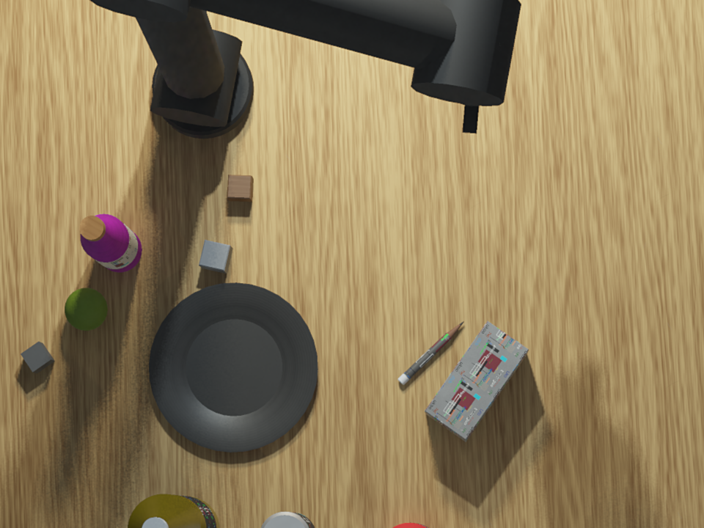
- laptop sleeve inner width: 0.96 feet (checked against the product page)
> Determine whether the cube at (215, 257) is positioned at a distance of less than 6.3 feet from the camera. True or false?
False.
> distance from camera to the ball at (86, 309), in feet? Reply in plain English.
Maybe 9.8 feet.
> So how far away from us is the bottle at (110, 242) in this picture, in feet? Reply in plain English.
The camera is 9.4 feet from the bottle at (110, 242).
